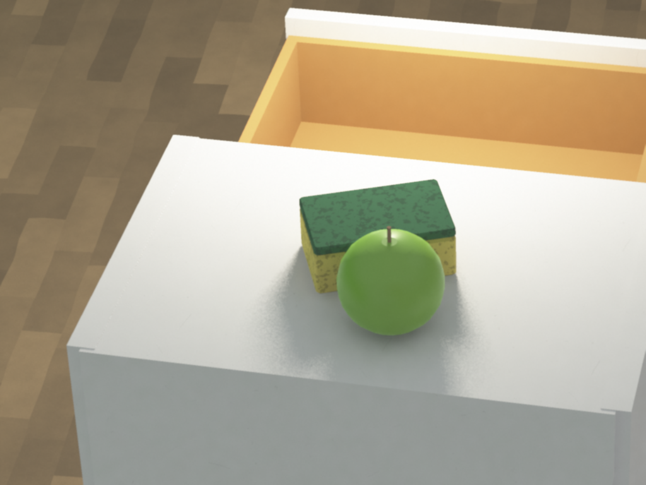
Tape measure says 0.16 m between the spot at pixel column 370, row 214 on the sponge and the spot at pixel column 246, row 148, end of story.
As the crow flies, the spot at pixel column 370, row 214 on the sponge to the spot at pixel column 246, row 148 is 0.16 m.
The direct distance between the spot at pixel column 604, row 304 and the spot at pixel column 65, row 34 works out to 1.47 m.
